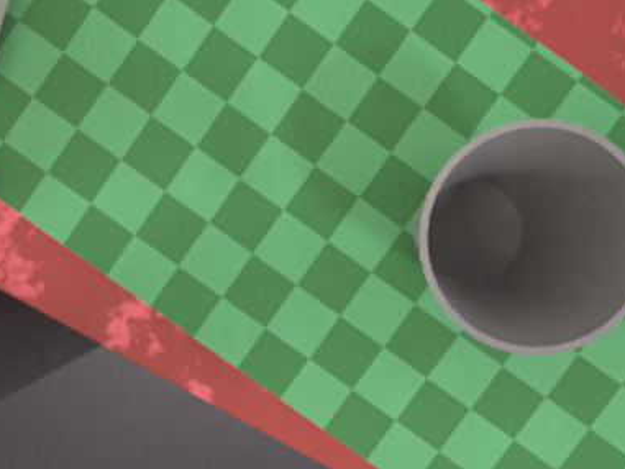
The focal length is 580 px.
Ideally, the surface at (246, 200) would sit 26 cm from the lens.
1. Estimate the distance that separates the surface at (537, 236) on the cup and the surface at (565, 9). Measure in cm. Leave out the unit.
12.9
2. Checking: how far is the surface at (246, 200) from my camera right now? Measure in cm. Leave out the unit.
33
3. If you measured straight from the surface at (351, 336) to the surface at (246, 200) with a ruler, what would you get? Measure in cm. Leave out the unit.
9.7
